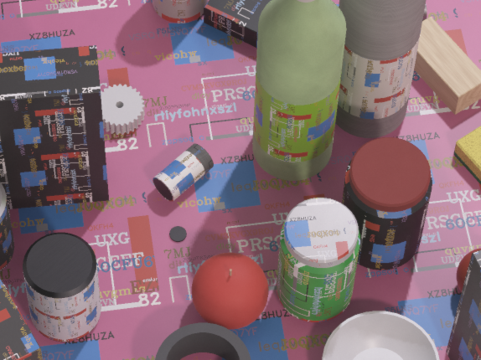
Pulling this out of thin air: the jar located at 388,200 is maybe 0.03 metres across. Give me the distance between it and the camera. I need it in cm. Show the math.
Real size ≈ 8.6 cm
Endpoints: (343, 198), (427, 209)
Apparent size = sqrt((427 - 343)^2 + (209 - 198)^2) = 85 px
Focal length ≈ 1930 px
Distance = focal length * real size / apparent size = 1930 * 8.6 / 85 = 195.3 cm
